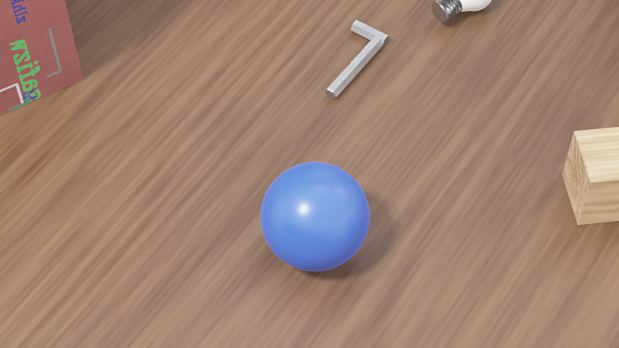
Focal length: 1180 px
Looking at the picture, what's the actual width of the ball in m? 0.055 metres
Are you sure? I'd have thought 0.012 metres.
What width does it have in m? 0.055 metres
